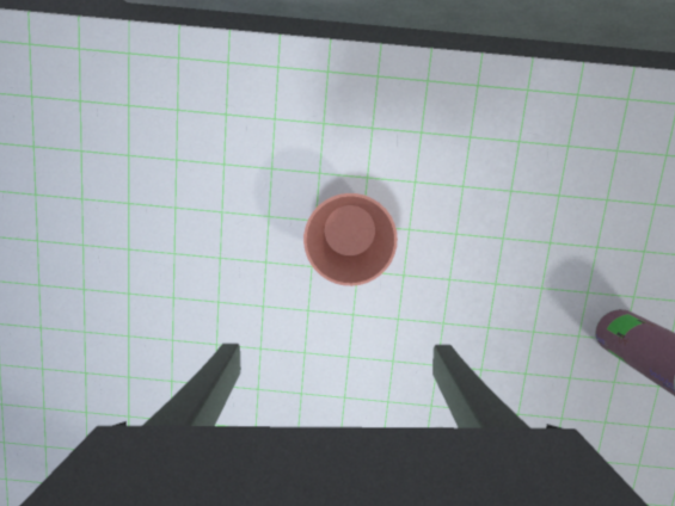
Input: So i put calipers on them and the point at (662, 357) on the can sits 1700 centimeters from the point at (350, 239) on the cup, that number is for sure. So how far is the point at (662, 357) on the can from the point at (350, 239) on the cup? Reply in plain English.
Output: 1700 centimeters can't be right. It looks like about 32.4 centimeters.
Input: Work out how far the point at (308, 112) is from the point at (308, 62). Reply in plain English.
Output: Straight line: 5.2 centimeters.
